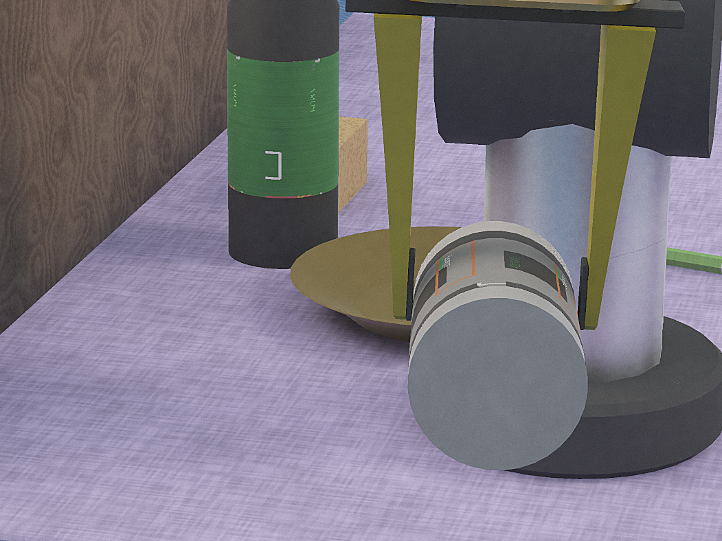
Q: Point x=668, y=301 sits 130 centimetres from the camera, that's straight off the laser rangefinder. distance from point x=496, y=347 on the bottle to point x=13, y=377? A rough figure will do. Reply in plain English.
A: I get 47 centimetres.
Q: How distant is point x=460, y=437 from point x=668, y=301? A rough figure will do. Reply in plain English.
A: I get 54 centimetres.
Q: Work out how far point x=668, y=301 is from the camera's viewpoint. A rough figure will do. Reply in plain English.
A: Depth: 130 centimetres.
